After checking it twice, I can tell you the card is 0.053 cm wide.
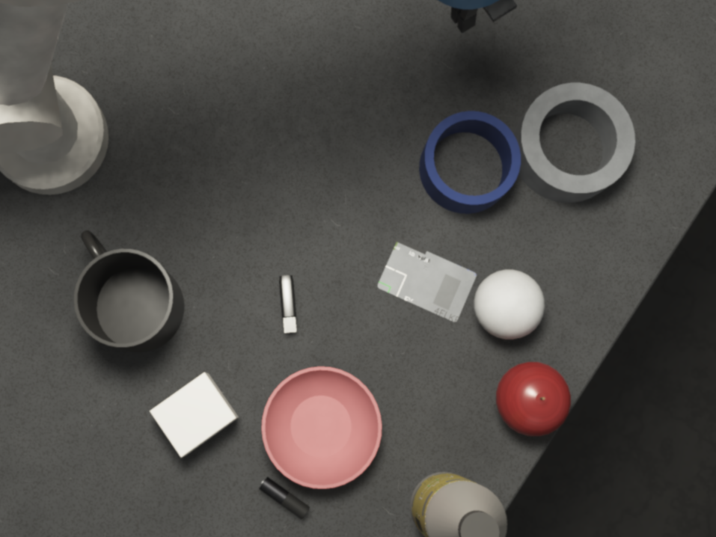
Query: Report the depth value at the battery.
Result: 0.975 m.
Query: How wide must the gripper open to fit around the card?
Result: I think there's been a mix-up: it looks like 0.053 m, not 0.053 cm.
